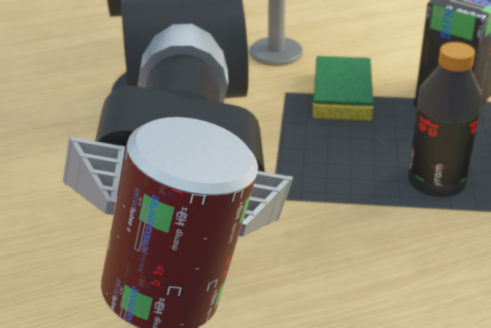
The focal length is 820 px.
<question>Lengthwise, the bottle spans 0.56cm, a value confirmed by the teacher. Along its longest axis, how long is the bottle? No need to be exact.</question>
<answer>It looks closer to 15cm, so I'd double-check that 0.56cm.</answer>
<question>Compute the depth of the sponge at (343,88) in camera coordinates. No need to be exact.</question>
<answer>93cm</answer>
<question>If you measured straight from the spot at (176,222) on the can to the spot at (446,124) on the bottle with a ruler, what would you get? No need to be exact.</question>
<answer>40cm</answer>
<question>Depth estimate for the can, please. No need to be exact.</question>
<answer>44cm</answer>
